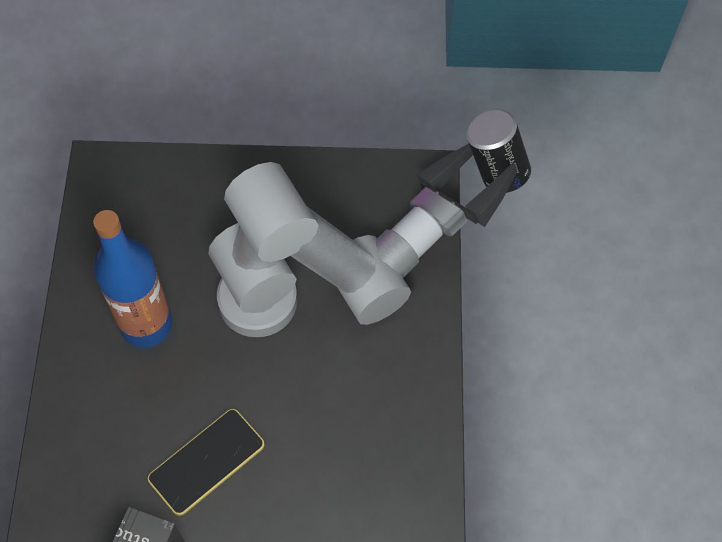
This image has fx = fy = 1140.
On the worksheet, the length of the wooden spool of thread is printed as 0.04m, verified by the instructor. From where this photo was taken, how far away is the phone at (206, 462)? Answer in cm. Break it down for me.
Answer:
Actual span ≈ 15.2 cm
Edge pixels: (162, 497), (250, 424)
Apparent span = √((250 - 162)² + (497 - 424)²) = 114 px
Depth = focal length · actual span / apparent span = 1140 · 15.2 / 114 = 152.0 cm
